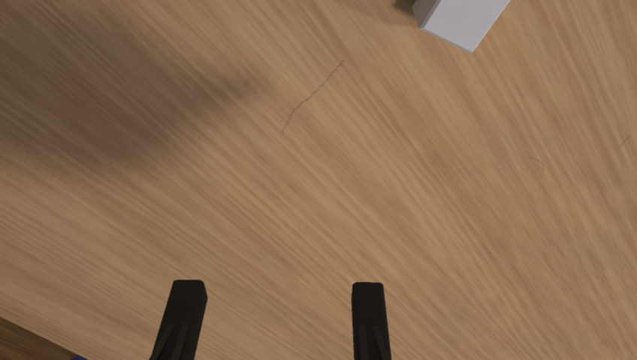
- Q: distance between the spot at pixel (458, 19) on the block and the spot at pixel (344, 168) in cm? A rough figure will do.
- about 9 cm
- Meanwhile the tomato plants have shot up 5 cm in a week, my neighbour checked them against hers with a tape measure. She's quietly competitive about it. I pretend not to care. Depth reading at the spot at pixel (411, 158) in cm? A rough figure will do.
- about 22 cm
